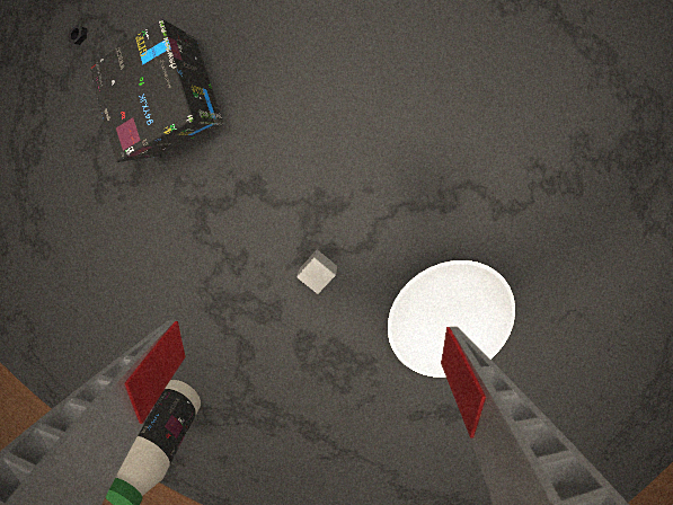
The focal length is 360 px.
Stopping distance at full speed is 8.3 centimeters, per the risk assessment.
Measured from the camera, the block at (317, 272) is 25 centimeters away.
